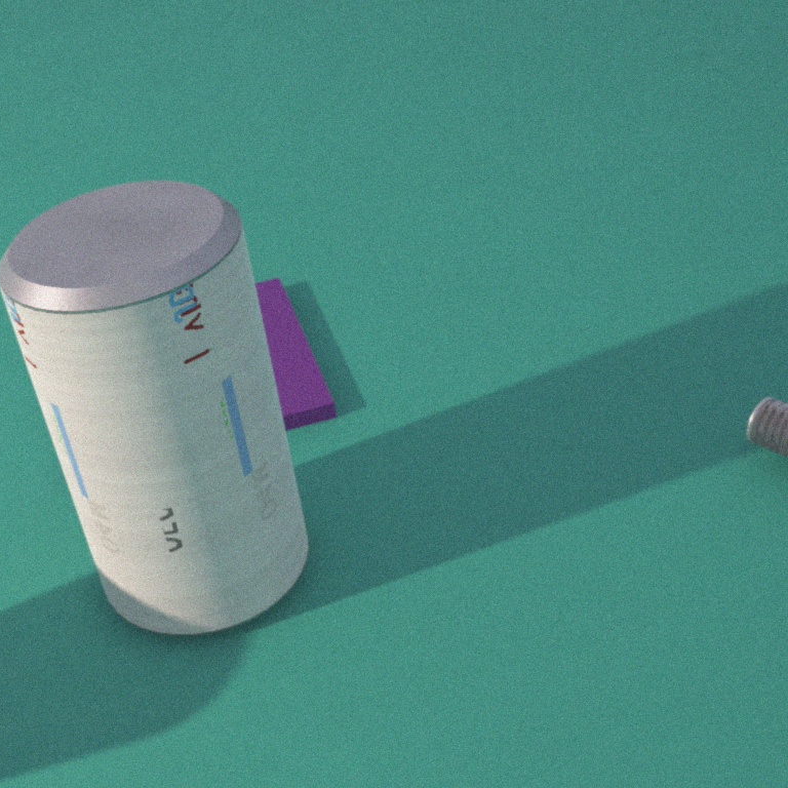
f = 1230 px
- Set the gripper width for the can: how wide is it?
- Maybe 6.3 cm.
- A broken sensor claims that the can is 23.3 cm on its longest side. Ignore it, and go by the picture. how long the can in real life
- Somewhere around 13.2 cm.
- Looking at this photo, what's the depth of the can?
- Roughly 31.6 cm.
